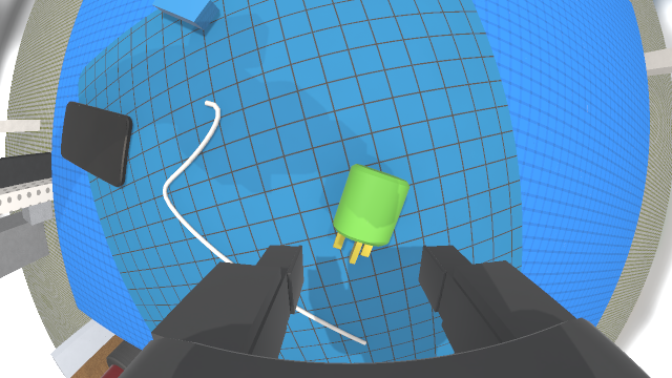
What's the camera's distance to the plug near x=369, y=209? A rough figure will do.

15 centimeters.

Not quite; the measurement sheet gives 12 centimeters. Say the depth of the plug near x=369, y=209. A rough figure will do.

12 centimeters.

